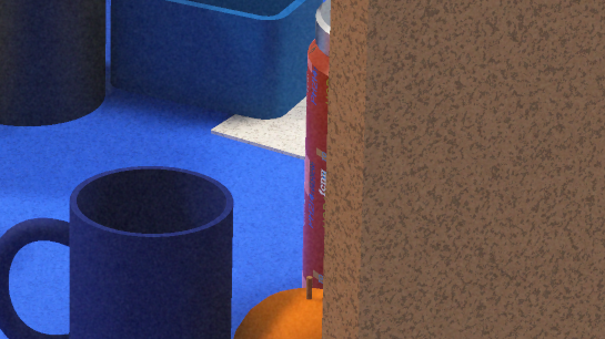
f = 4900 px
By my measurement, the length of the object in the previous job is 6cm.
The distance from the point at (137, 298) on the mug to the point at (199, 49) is 34cm.
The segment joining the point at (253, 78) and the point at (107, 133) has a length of 8cm.
